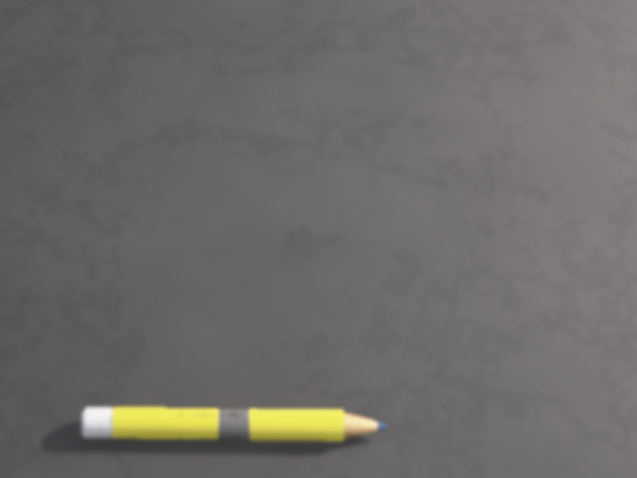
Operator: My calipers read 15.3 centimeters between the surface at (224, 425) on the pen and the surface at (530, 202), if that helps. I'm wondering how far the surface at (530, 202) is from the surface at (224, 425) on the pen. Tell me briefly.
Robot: 15.3 centimeters, going by the figure you gave.
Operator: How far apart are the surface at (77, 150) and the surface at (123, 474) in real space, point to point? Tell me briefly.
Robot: I get 14 centimeters.
